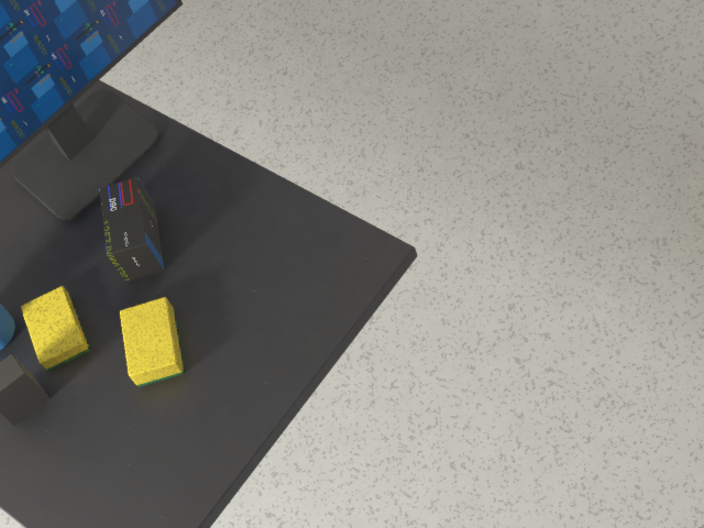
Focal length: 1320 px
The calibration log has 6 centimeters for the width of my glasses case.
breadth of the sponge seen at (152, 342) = 8 centimeters
